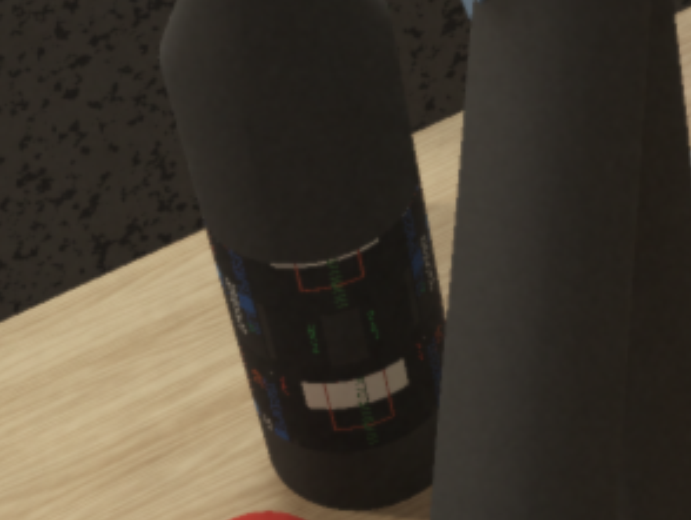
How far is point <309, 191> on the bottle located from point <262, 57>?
60 mm.
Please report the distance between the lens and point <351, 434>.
945 mm.
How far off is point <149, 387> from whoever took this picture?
1051 mm.
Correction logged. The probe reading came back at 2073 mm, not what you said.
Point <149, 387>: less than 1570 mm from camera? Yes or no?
No.
